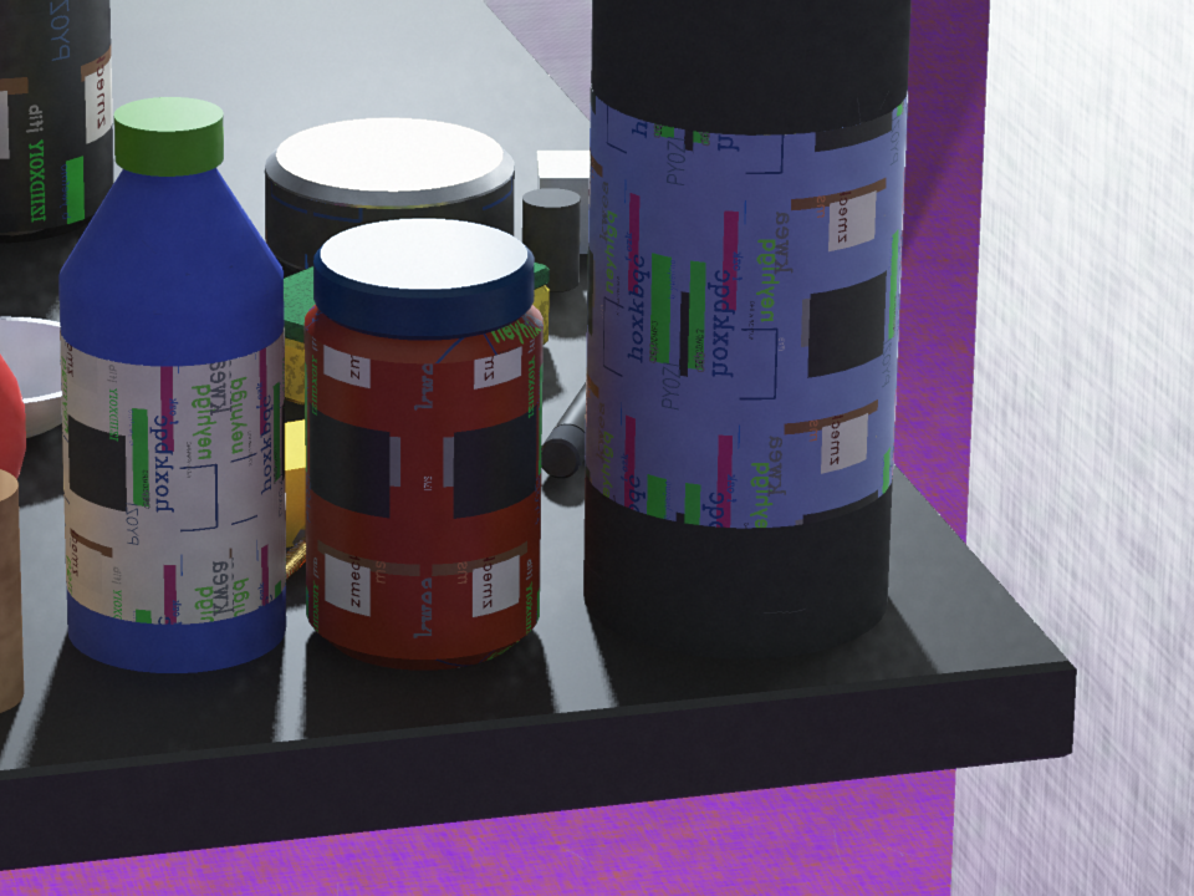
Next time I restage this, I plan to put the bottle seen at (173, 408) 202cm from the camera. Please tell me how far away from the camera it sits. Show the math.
Real span ~ 16.1 cm
Edges: (167, 97), (178, 672)
Span in the image = sqrt((178 - 167)**2 + (672 - 97)**2) = 575 px
Focal length ~ 5200 px
Depth = focal length * real span / span in the image = 5200 * 16.1 / 575 = 145.6 cm
